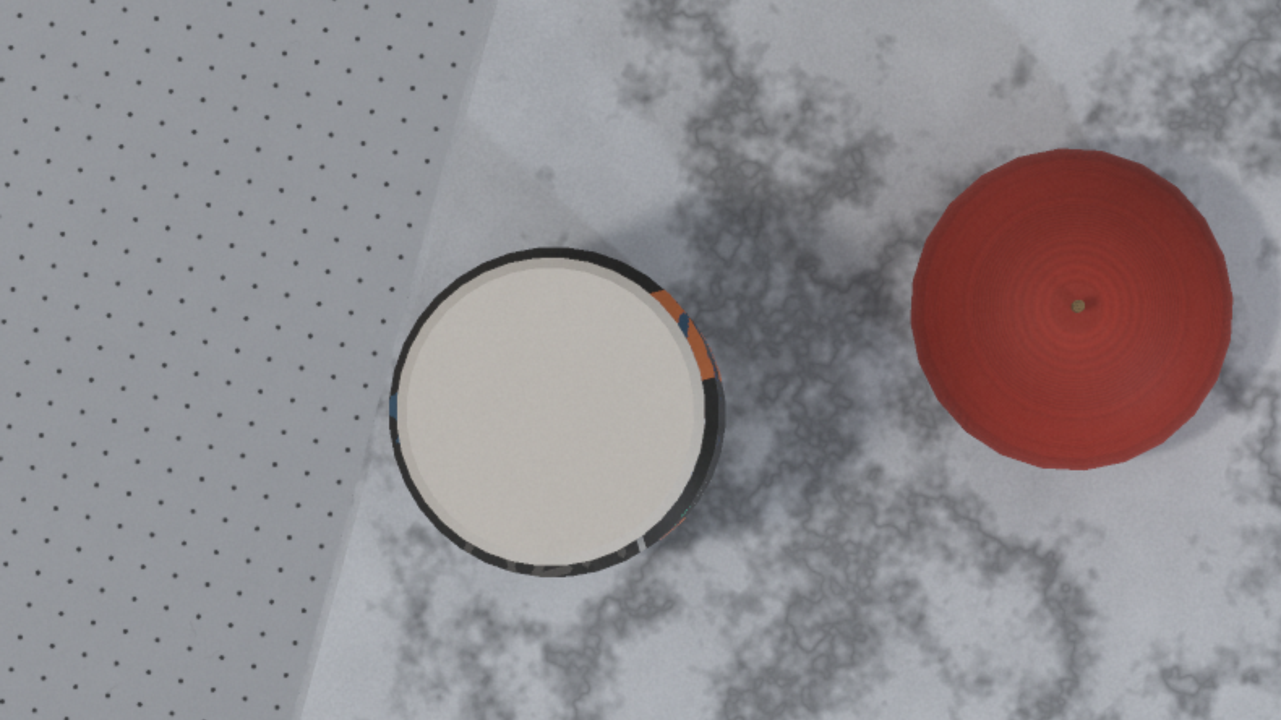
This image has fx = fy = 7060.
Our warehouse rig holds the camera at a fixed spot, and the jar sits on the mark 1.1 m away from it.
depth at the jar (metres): 1.1
